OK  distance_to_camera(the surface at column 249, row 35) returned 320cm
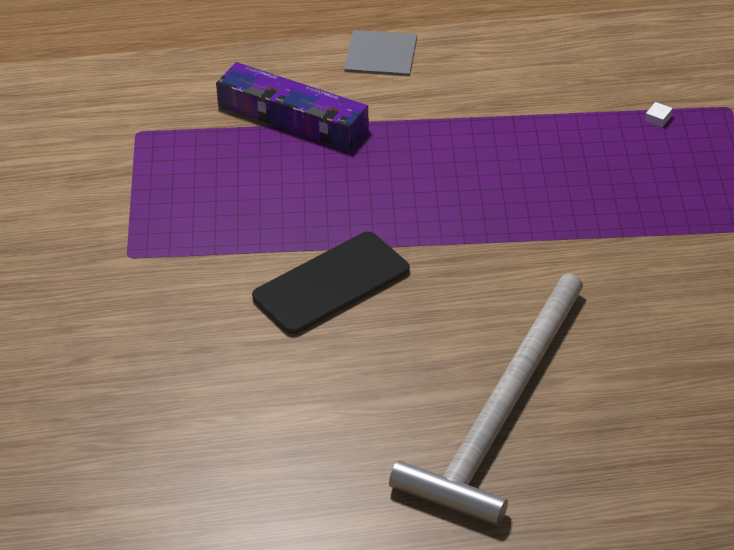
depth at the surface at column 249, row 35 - 320cm.
